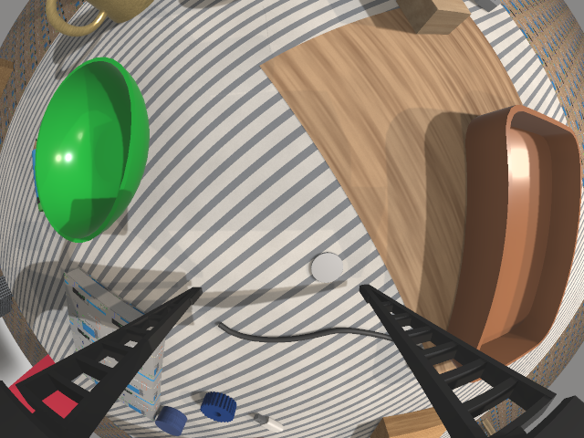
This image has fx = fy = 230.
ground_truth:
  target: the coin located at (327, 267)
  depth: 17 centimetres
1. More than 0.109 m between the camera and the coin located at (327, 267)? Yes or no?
Yes
